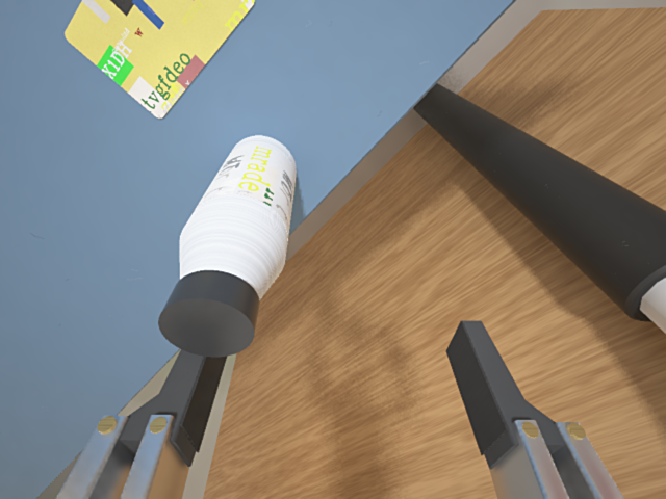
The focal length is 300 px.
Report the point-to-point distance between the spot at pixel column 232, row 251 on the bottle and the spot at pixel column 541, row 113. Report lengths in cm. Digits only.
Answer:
70.6
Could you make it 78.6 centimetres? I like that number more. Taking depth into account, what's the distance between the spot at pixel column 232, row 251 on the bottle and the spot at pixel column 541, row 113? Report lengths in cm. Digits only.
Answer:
70.6
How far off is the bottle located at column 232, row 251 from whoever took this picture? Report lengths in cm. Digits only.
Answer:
10.9
